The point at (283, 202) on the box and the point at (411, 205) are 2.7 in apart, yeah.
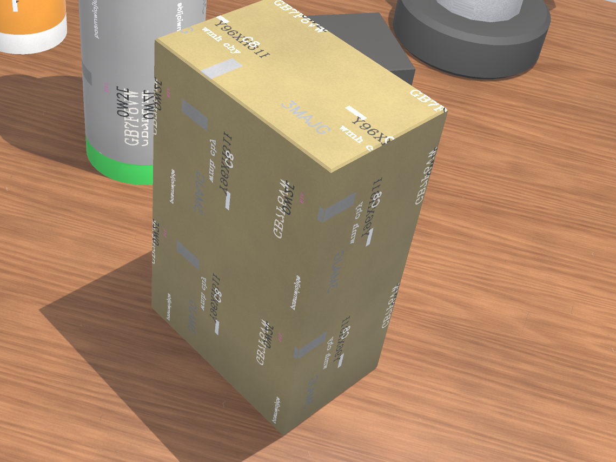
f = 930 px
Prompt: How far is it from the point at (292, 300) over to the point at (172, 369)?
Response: 4.5 in

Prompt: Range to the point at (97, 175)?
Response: 23.7 in

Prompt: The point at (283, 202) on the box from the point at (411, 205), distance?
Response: 2.7 in

